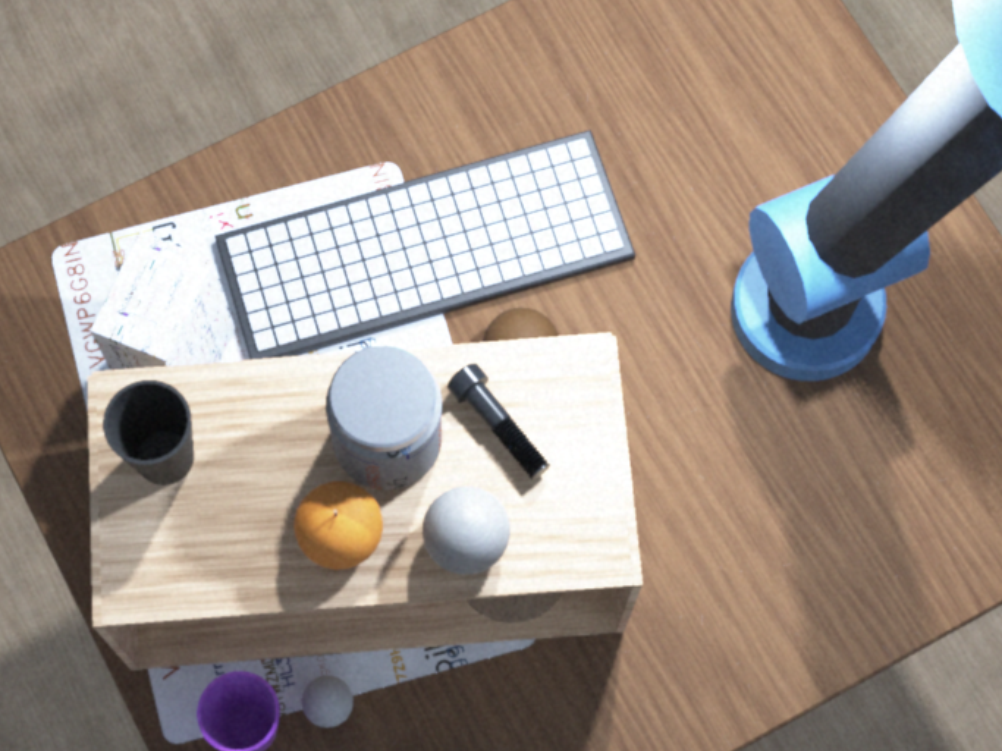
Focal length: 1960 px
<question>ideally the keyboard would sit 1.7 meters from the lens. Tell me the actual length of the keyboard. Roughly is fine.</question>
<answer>About 0.4 meters.</answer>
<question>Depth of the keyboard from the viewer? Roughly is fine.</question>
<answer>About 1.8 meters.</answer>
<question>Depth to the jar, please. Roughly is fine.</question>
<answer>About 1.4 meters.</answer>
